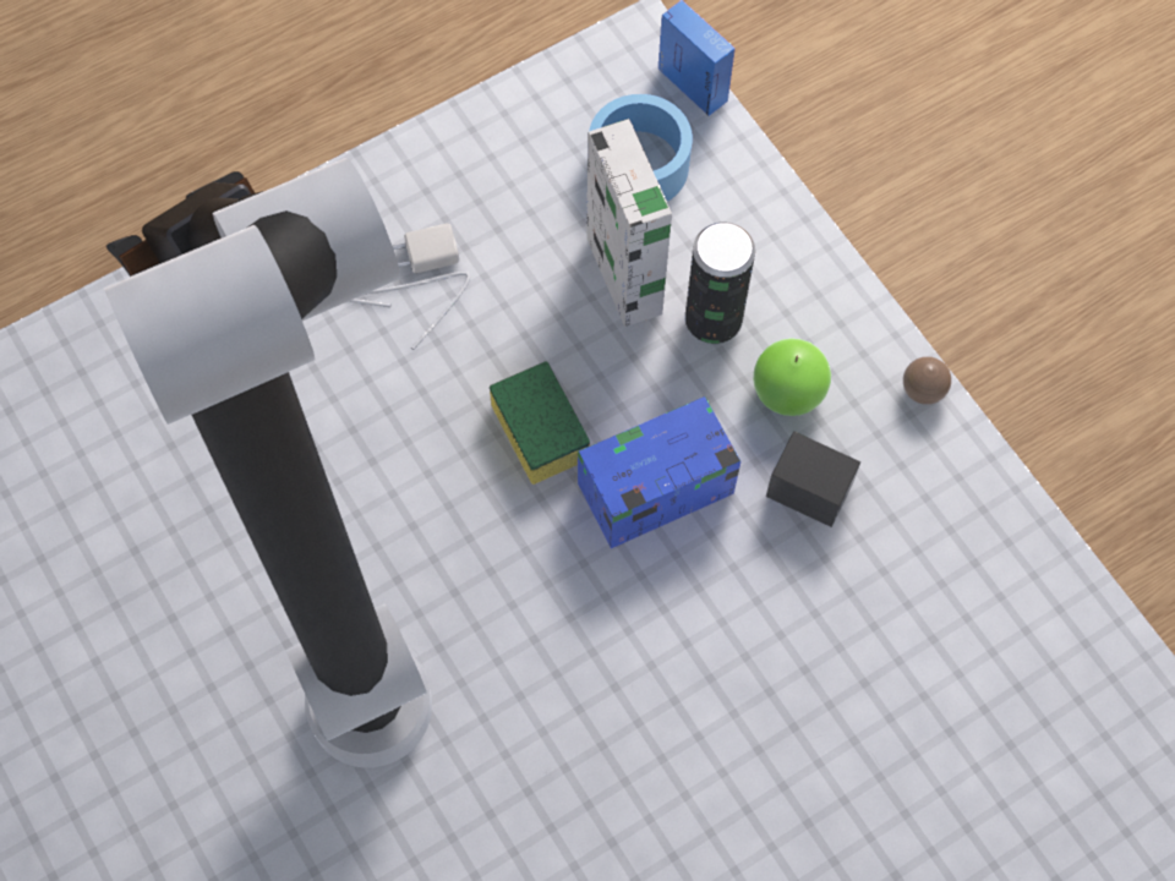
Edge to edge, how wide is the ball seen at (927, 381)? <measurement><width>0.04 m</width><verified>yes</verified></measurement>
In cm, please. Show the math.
Physical size = 4.0 cm, as given
Answer: 4.0 cm
